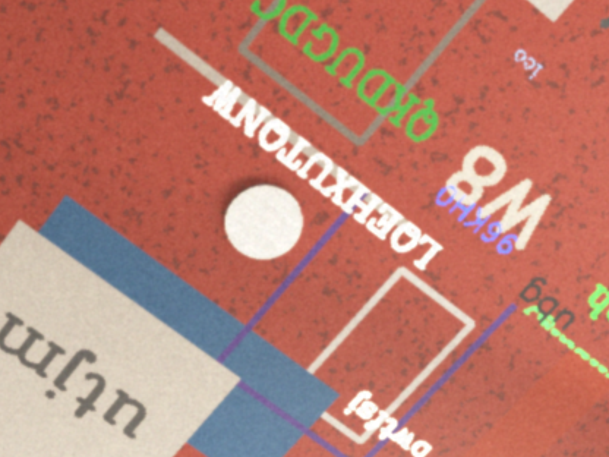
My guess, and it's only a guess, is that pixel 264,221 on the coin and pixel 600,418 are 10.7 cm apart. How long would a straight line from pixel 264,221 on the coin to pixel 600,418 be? ~11.1 cm
